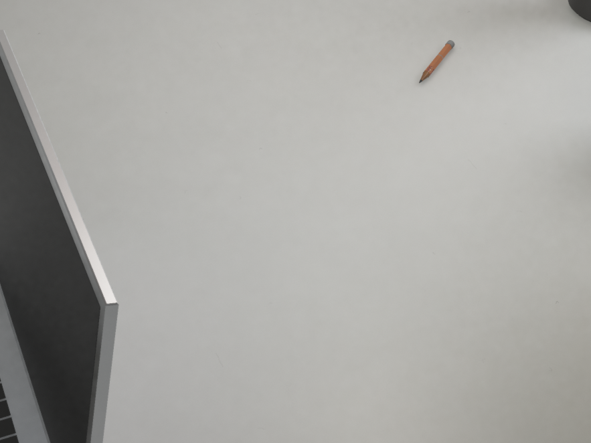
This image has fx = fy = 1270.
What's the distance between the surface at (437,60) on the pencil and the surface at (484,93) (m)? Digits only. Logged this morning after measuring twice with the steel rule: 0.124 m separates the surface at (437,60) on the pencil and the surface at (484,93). 0.124
